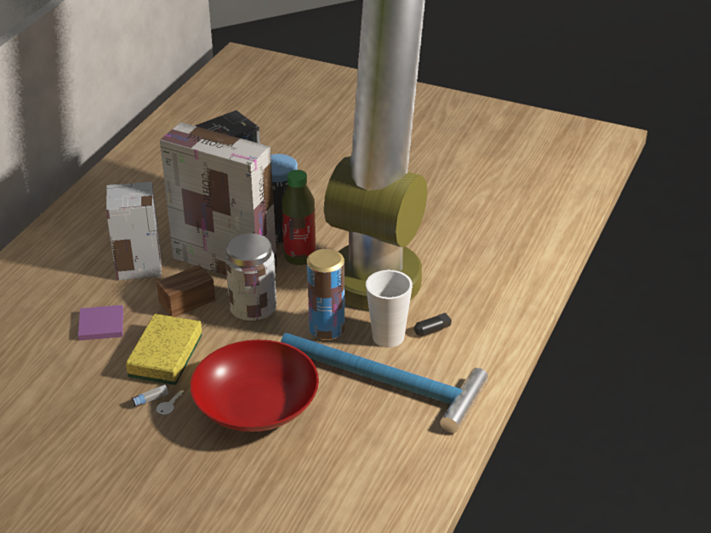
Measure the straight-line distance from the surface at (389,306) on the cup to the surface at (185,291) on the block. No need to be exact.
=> 0.3 m
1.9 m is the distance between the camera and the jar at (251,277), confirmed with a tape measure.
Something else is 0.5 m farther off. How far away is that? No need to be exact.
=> 2.4 m
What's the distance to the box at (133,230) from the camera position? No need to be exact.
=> 2 m
